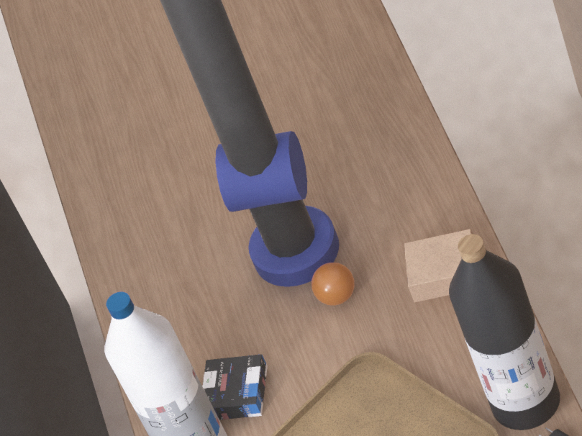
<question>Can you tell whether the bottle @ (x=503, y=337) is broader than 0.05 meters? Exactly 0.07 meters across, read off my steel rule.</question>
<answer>yes</answer>
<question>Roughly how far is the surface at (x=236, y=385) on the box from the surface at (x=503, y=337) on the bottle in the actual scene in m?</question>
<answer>0.35 meters</answer>
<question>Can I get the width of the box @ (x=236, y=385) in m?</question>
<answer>0.06 meters</answer>
